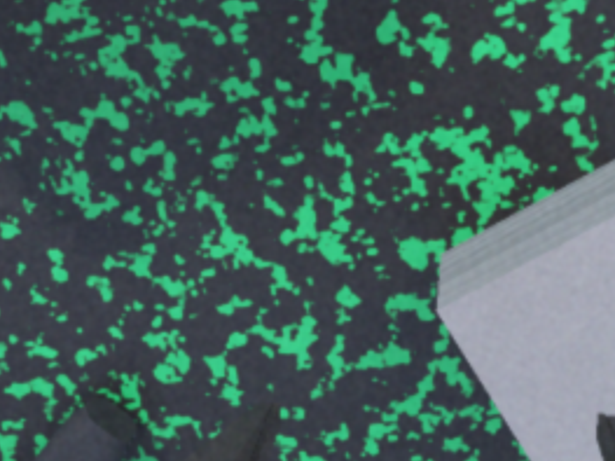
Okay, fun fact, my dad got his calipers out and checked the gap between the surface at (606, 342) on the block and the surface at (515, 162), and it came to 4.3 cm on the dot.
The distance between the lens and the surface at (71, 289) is 22.3 cm.
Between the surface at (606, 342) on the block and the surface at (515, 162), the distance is 4.3 cm.
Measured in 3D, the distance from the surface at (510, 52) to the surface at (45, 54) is 9.6 cm.
